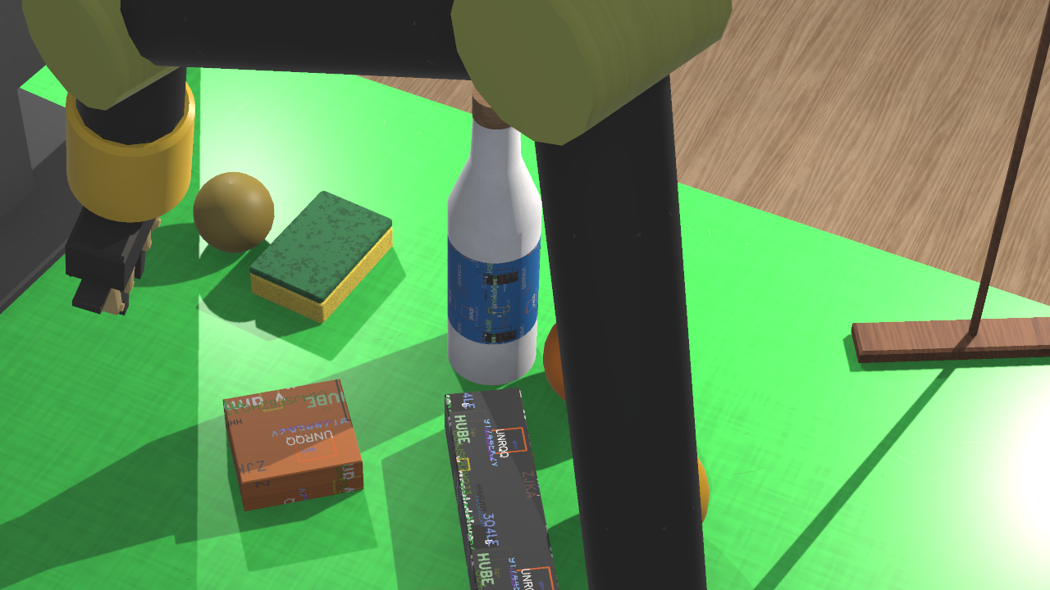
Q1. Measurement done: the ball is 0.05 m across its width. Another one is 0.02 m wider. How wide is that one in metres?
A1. 0.07 m.

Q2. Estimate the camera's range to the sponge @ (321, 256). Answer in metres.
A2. About 1.35 m.

